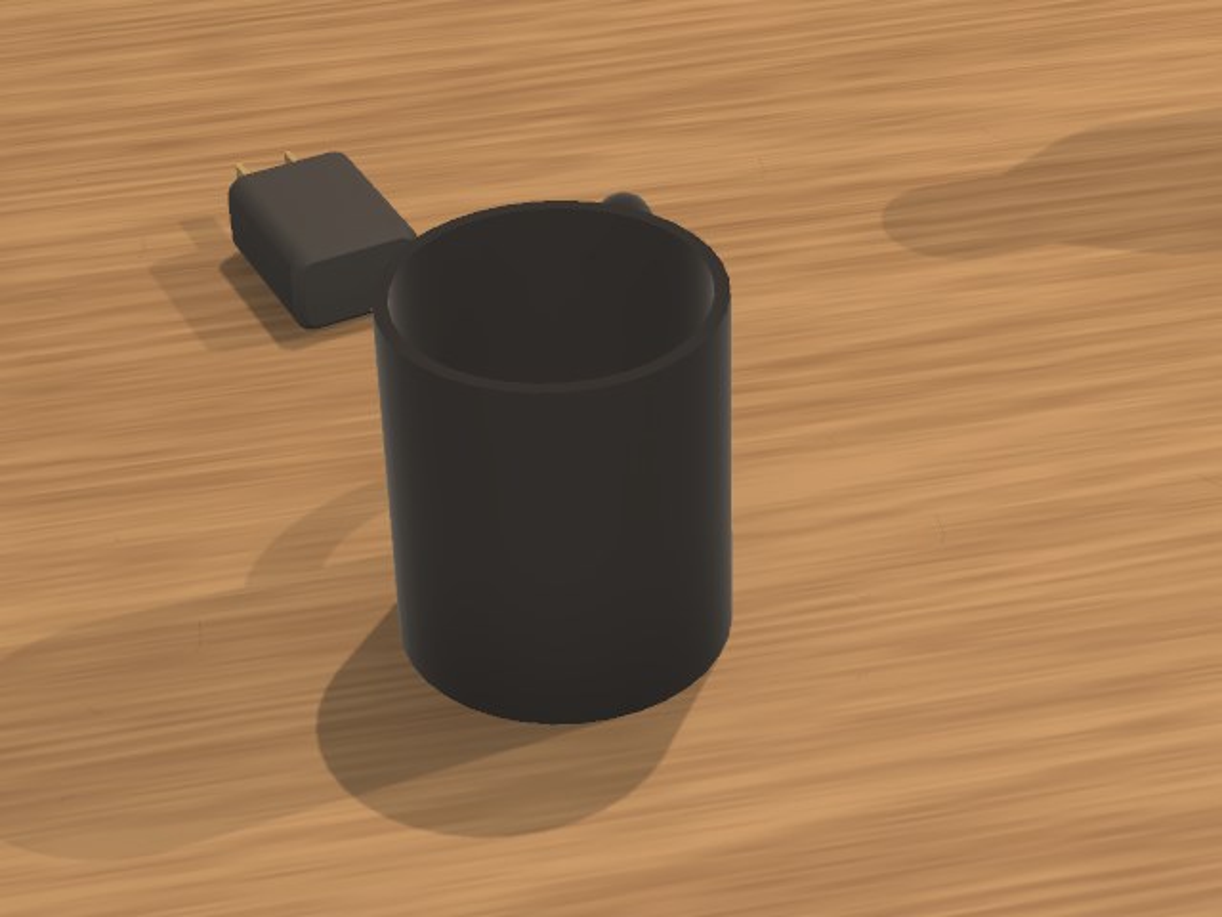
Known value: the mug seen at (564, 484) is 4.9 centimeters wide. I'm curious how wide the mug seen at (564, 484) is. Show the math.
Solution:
Real size ≈ 4.9 cm, as given
There's nothing to calculate: the width is 4.9 cm.
